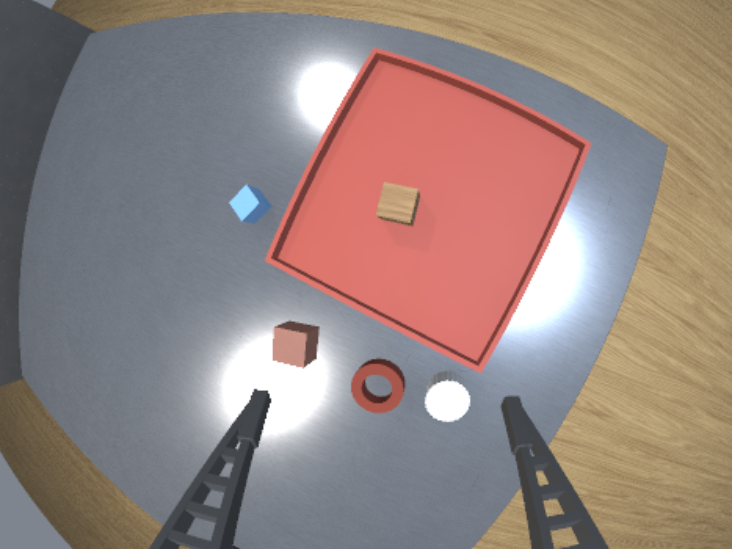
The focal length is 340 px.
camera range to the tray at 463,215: 320 mm
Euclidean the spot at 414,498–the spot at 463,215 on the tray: 333 mm
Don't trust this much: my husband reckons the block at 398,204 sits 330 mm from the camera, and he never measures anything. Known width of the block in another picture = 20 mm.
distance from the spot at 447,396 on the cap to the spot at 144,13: 2316 mm
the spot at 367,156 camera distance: 338 mm
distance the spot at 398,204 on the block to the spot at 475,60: 198 mm
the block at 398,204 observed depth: 301 mm
